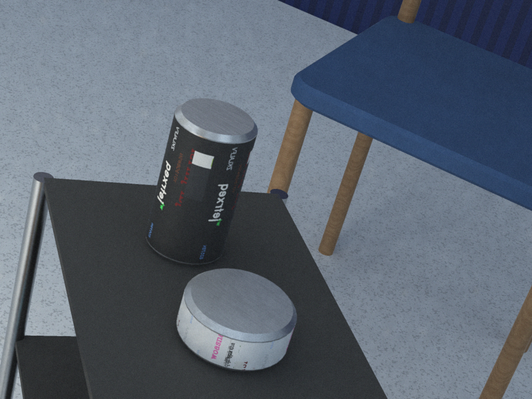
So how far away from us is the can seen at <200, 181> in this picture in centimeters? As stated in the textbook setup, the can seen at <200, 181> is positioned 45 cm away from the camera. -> 45
